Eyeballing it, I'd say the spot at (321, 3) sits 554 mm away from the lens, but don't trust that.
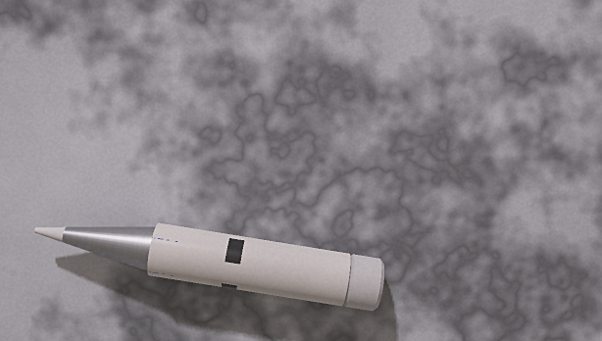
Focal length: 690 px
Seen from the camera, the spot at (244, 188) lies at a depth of 192 mm.
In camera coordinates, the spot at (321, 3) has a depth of 184 mm.
